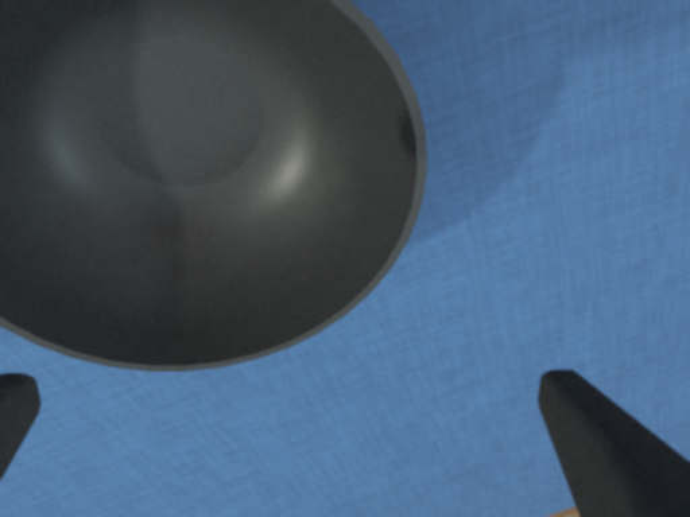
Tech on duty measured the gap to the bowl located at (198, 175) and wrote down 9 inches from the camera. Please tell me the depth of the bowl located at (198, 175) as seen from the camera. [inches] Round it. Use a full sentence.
The bowl located at (198, 175) is at a depth of 9 inches.

